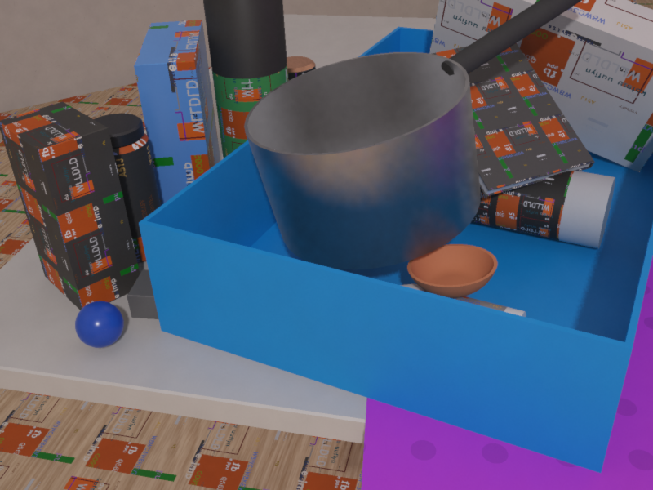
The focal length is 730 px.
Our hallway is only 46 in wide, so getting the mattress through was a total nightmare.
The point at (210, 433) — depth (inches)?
Around 55 in.
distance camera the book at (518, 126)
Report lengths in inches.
Around 30.4 in.
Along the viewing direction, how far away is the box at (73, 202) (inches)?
Around 26 in.
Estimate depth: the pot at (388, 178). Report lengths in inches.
Around 22.5 in.
